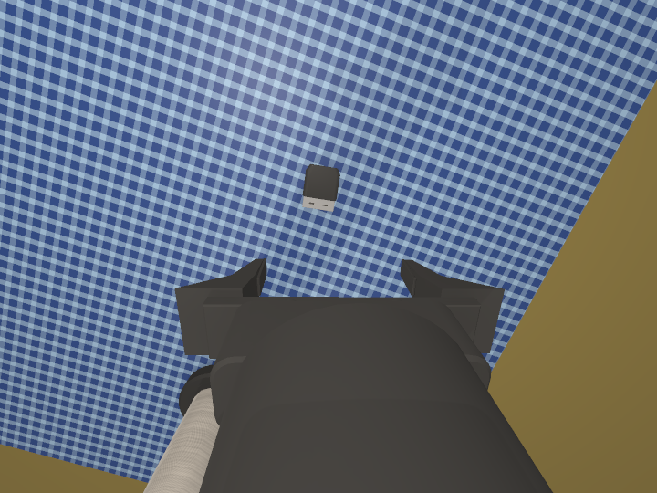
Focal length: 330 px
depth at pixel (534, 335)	140 centimeters
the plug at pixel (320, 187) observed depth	34 centimeters
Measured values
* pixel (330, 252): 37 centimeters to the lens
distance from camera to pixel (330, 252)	37 centimeters
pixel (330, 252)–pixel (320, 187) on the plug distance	7 centimeters
